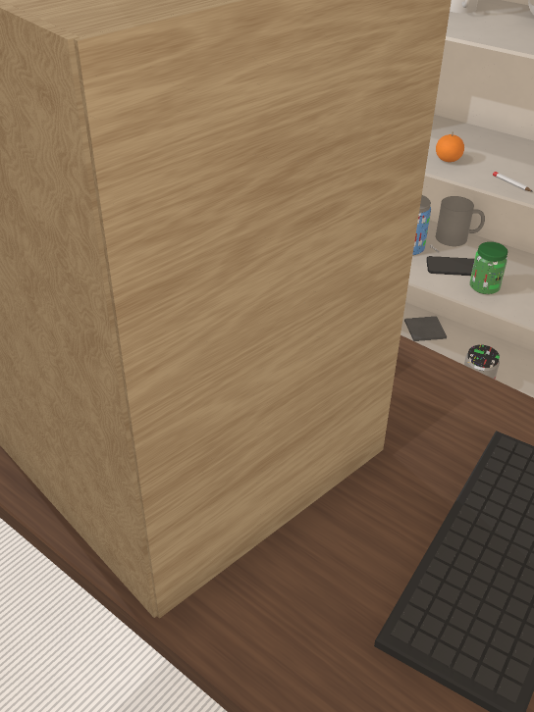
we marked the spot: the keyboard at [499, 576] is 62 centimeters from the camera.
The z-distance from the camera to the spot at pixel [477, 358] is 176 centimeters.
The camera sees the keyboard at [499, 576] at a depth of 62 centimeters.
